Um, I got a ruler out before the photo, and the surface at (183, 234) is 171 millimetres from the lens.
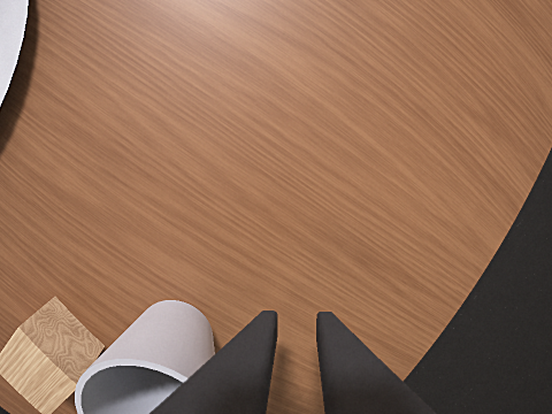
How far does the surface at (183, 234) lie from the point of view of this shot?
171 millimetres
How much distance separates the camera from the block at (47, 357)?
133 millimetres
